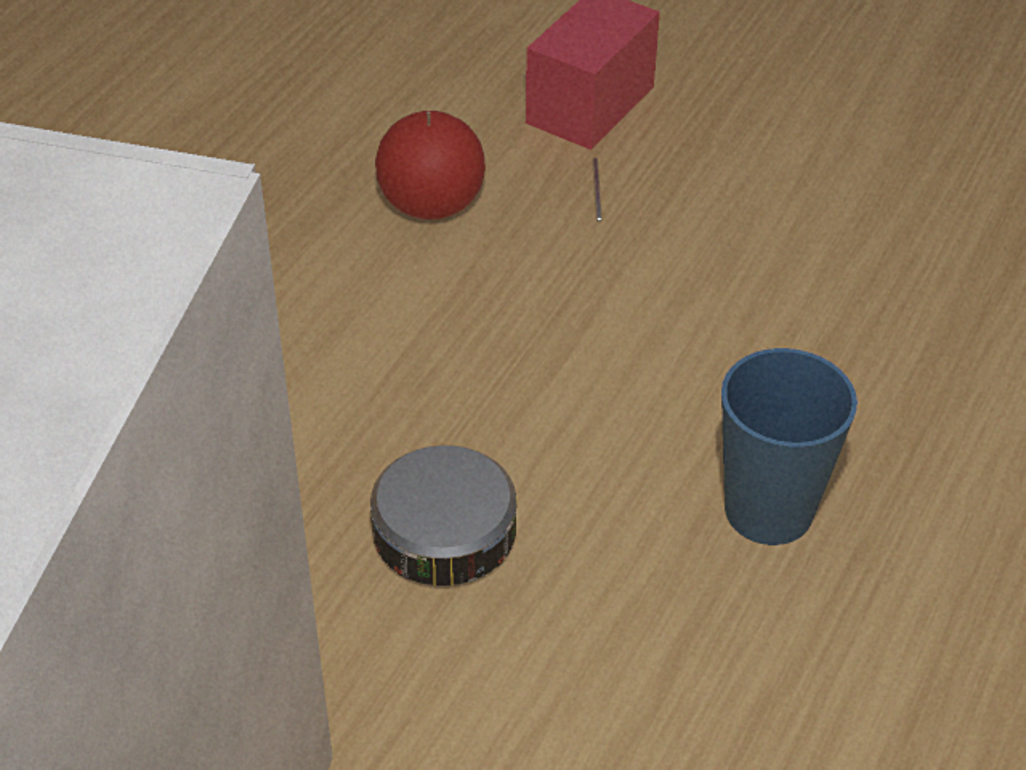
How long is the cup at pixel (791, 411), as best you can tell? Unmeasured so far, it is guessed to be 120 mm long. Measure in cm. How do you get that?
Depth ≈ 101.6 cm
Endpoints: (789, 348), (789, 541)
Size in the image = 541 - 348 = 193 px
Focal length ≈ 1750 px
Physical size = depth × size in the image / focal length = 101.6 × 193 / 1750 = 11.2 cm
